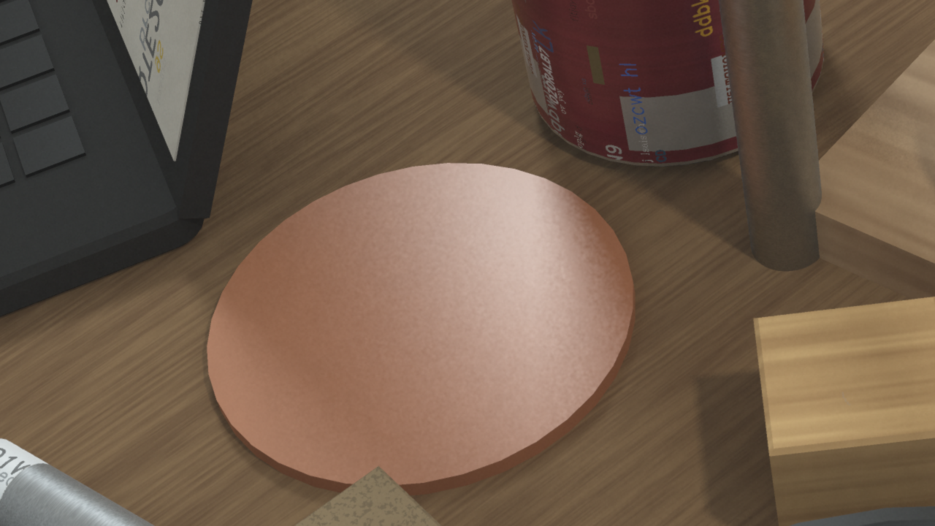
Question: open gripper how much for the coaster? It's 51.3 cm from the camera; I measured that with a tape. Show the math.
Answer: Distance = 51.3 cm (as stated)
Edge pixels: (210, 377), (632, 283)
Span in pixels = √((632 − 210)² + (377 − 283)²) = 432 px
Focal length ≈ 2230 px
Real span = distance × span in pixels / focal length = 51.3 × 432 / 2230 = 9.9 cm
